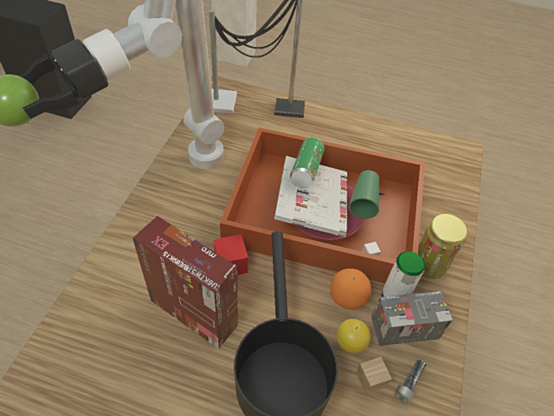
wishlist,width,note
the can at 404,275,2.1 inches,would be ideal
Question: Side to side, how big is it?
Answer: 2 inches.

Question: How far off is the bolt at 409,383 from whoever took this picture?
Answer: 34.2 inches.

